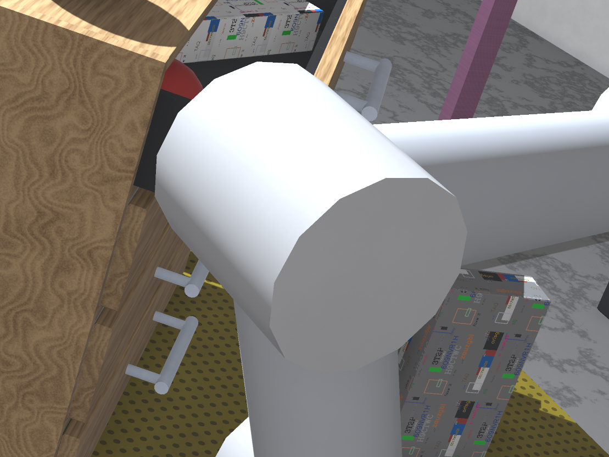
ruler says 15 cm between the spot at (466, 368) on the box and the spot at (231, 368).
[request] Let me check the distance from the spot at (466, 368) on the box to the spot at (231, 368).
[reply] 15 cm
